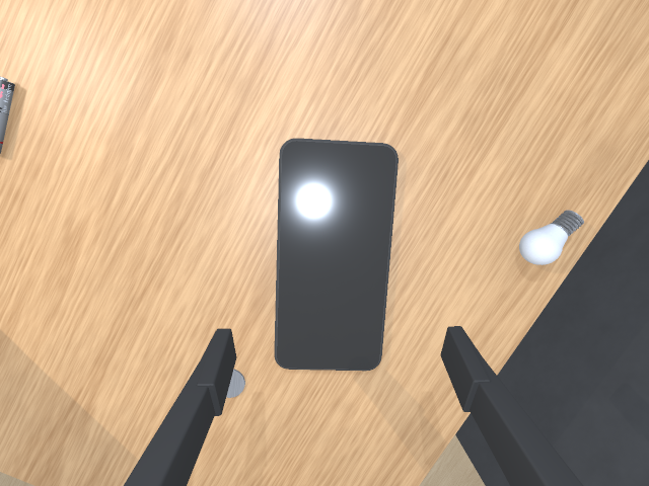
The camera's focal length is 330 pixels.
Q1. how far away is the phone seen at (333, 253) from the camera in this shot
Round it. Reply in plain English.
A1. The camera is 22 cm from the phone seen at (333, 253).

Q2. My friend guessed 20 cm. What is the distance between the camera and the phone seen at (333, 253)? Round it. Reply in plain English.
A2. Close to 22 cm.

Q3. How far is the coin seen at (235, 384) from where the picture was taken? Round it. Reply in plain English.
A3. Looks like 24 cm.

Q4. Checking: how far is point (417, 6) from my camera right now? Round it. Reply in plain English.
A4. Approximately 21 cm.

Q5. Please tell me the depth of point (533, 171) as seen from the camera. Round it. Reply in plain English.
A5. I'd say 23 cm.

